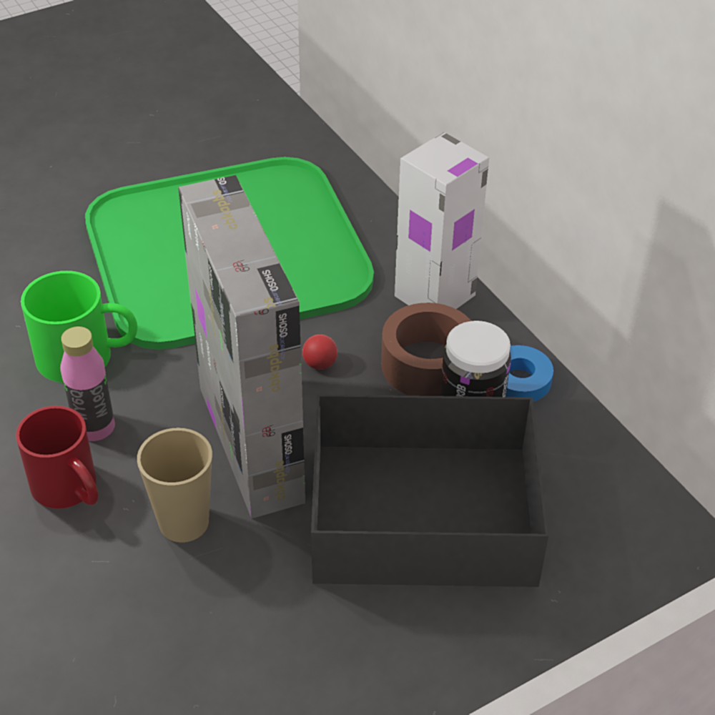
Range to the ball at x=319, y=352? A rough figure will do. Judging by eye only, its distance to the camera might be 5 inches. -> 57 inches.
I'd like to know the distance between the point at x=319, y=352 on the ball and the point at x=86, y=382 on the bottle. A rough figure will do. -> 10 inches.
